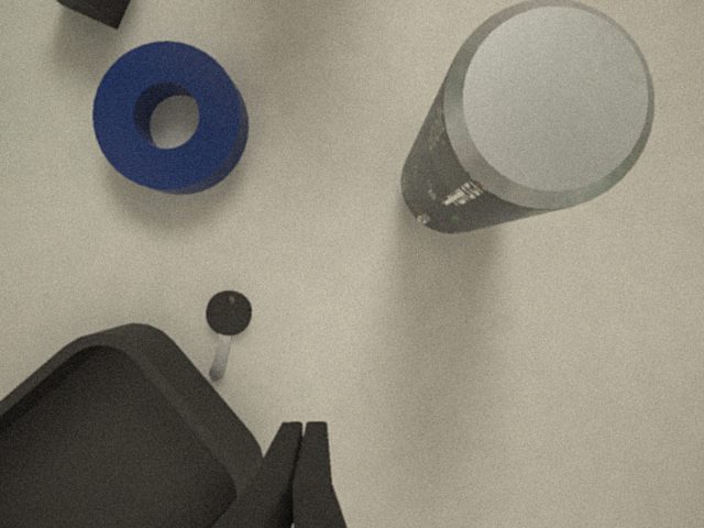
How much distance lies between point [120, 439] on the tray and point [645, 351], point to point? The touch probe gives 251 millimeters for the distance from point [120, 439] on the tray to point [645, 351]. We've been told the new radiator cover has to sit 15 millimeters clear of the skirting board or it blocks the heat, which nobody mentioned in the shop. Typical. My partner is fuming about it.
251 millimeters

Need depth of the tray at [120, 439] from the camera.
Approx. 231 millimeters

